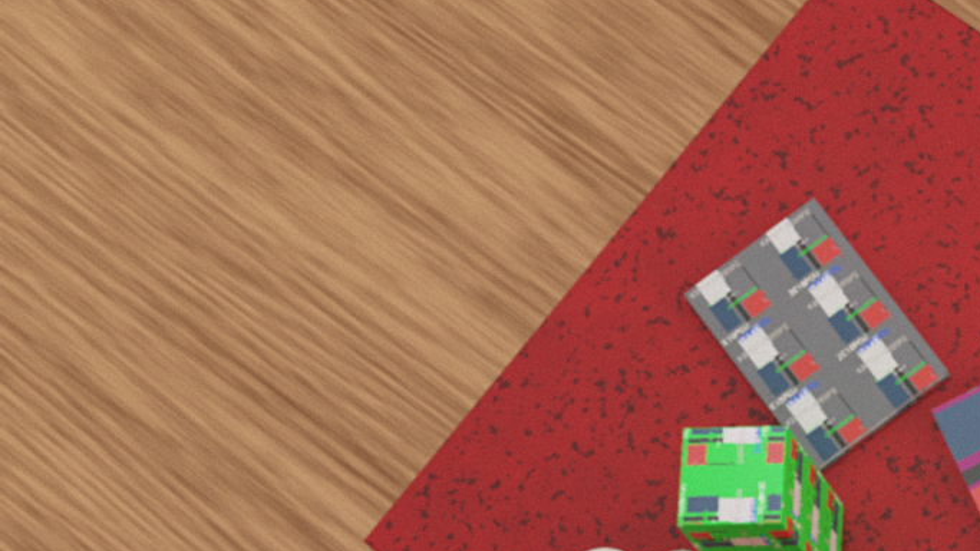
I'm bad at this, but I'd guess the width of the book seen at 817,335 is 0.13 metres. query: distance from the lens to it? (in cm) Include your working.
Physical size: about 12.0 cm
Opposite edges: (752, 383), (881, 286)
Size in pixels = sqrt((881 - 752)^2 + (383 - 286)^2) = 161 px
Focal length: about 4640 px
Distance from the camera = focal length * physical size / size in pixels = 4640 * 12.0 / 161 = 345.8 cm
